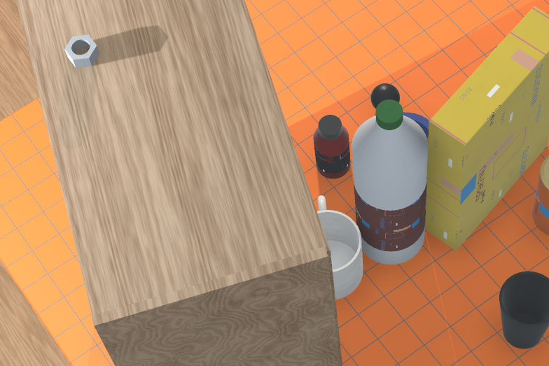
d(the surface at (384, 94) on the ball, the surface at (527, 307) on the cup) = 35 centimetres
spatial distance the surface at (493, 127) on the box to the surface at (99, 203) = 56 centimetres
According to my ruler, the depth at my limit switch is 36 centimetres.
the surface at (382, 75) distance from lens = 189 centimetres
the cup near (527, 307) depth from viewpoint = 169 centimetres
